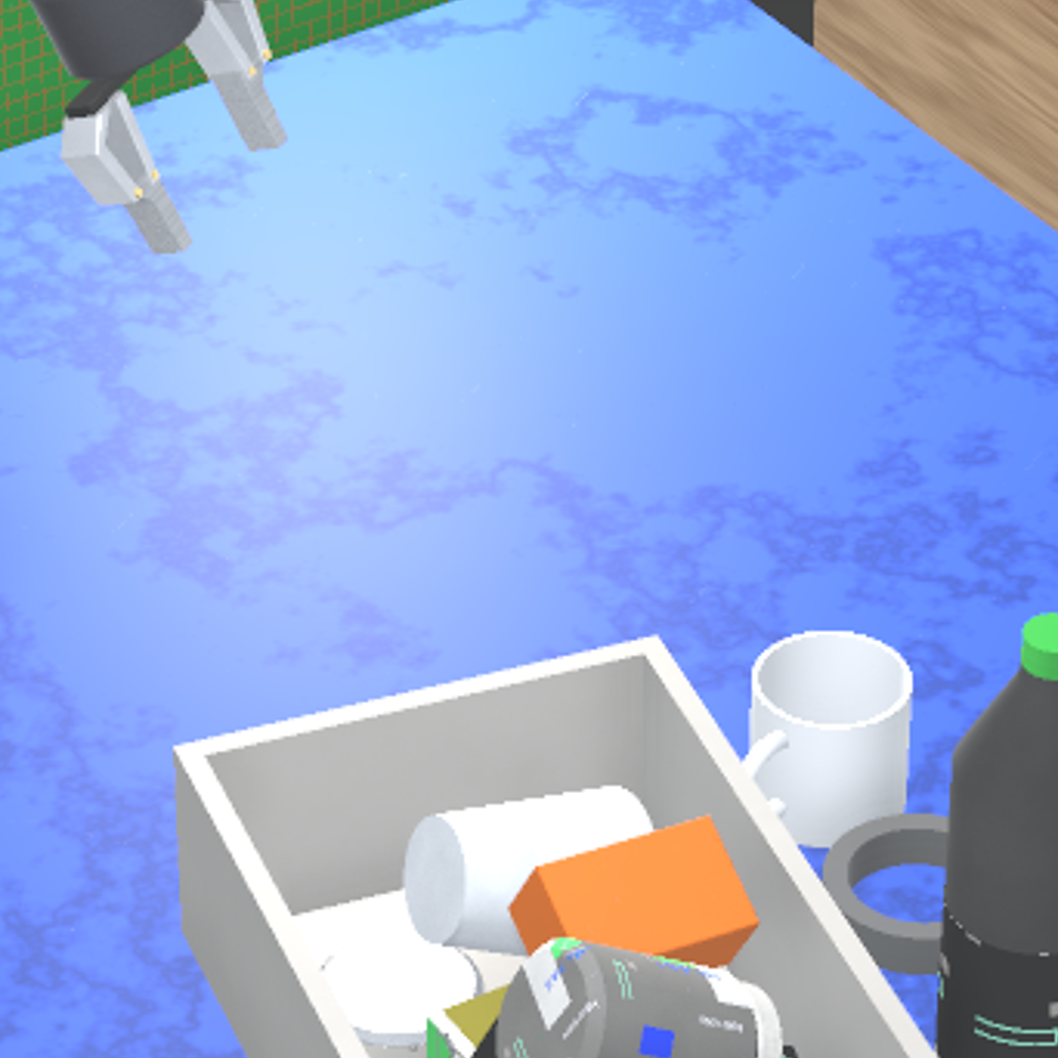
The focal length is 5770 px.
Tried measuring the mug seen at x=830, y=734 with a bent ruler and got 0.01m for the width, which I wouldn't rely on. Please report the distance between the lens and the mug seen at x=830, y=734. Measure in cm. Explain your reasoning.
Actual size ≈ 8.2 cm
Endpoints: (751, 735), (909, 743)
Size in the image = √((909 − 751)² + (743 − 735)²) = 158 px
Distance from the camera = focal length × actual size / size in the image = 5770 × 8.2 / 158 = 299.5 cm
